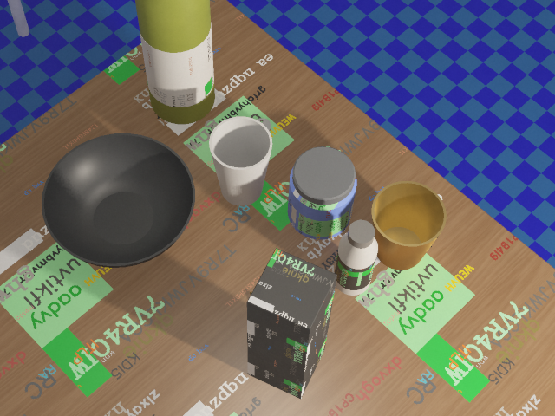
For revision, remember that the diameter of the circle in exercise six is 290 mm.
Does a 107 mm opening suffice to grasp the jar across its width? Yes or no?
yes
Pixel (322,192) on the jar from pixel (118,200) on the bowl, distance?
The Euclidean distance from pixel (322,192) on the jar to pixel (118,200) on the bowl measures 275 mm.
